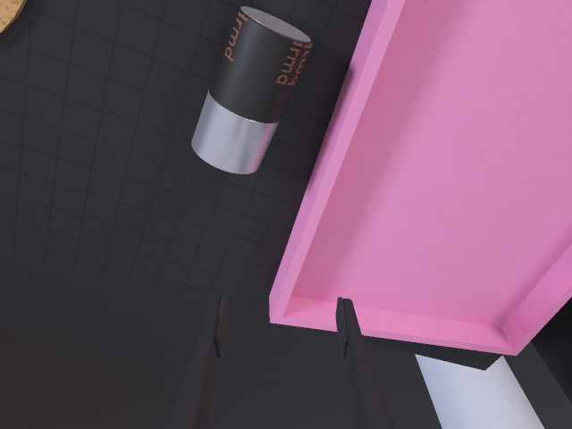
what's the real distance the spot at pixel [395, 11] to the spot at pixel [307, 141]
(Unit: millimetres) The vector from the spot at pixel [395, 11] to the spot at pixel [307, 141] has a length of 73 millimeters.
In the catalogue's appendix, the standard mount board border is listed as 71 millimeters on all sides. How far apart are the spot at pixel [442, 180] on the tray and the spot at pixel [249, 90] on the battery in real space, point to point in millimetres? The distance from the spot at pixel [442, 180] on the tray to the spot at pixel [249, 90] on the battery is 122 millimeters.
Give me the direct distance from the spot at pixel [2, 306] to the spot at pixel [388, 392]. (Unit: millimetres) The spot at pixel [2, 306] and the spot at pixel [388, 392] are 1440 millimeters apart.
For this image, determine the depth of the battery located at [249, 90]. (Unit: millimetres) Relative to the camera, the battery located at [249, 90] sits at a depth of 159 millimeters.
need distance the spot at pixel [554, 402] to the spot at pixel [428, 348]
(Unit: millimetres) Going straight from the spot at pixel [554, 402] to the spot at pixel [428, 348] covers 1979 millimeters.
